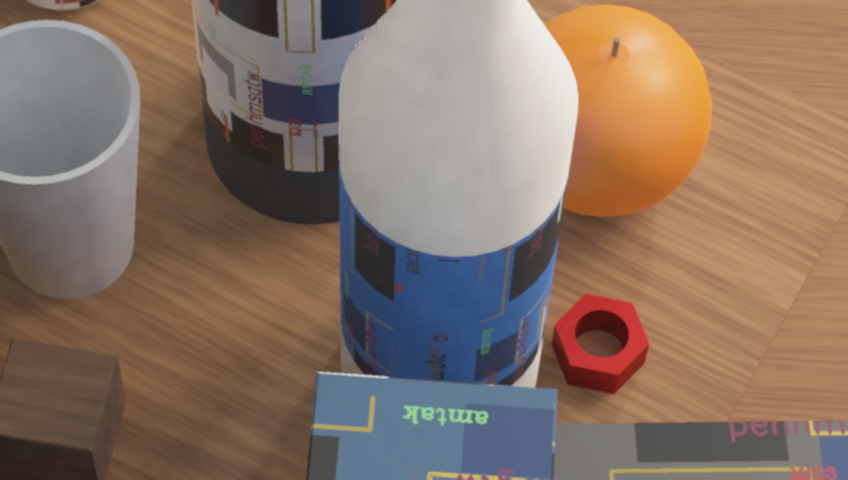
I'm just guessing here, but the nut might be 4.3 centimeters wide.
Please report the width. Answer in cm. 3.6
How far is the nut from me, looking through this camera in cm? 88.6
